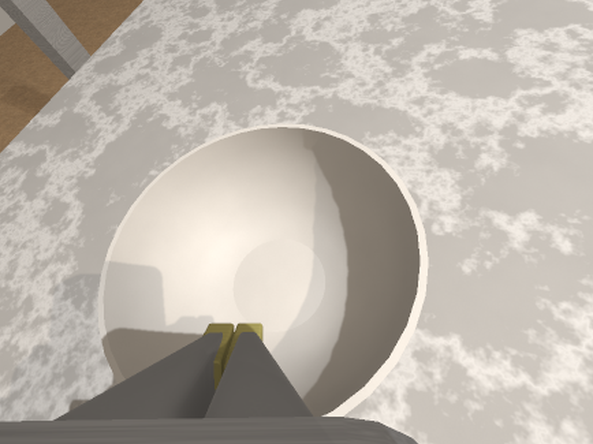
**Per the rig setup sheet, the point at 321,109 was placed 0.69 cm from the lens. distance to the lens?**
0.69 cm can't be right. It looks like about 27.1 cm.

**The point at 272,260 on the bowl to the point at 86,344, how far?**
Around 14.5 cm

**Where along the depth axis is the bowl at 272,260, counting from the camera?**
Around 20.1 cm

